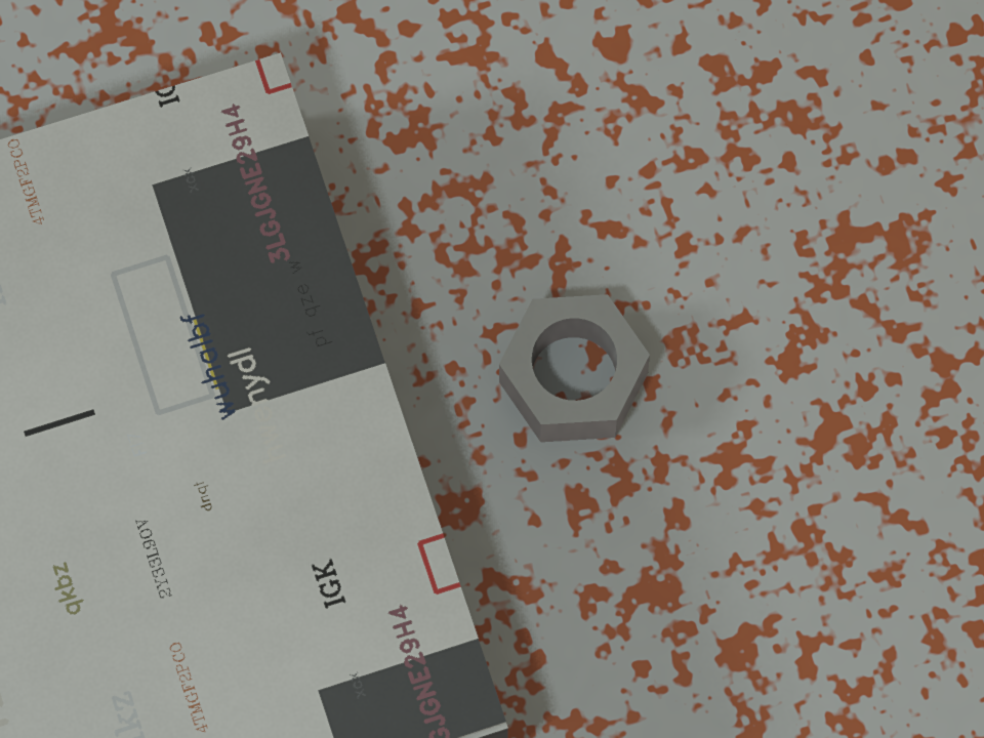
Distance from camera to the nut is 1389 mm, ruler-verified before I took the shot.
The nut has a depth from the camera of 1389 mm.
